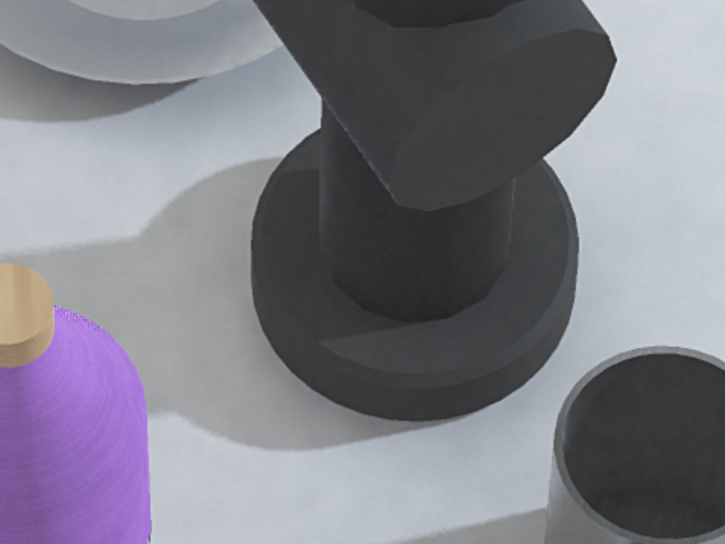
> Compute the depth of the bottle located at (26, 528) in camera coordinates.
1.9m
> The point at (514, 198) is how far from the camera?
2.2m
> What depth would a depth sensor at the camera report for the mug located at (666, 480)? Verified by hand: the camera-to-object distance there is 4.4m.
4.4m
